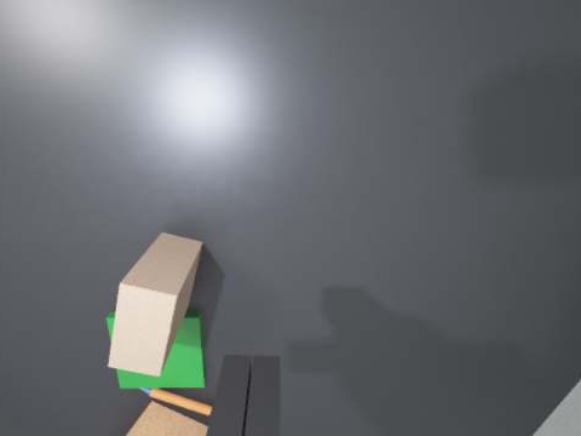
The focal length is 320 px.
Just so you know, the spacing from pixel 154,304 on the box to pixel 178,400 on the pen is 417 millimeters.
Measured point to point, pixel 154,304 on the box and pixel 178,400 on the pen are 417 millimeters apart.
